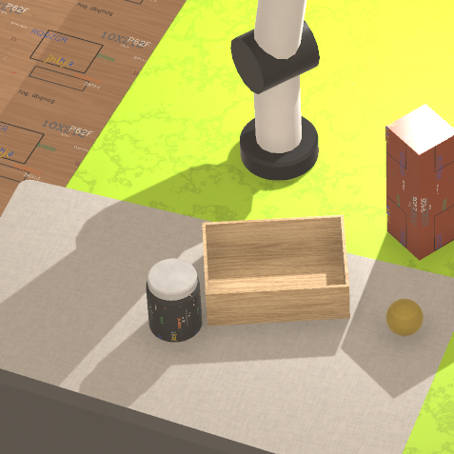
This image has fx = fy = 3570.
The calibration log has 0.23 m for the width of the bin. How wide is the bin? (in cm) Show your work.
Actual size: about 23.0 cm (from the question)
No estimate is needed, so the answer is 23.0 cm.
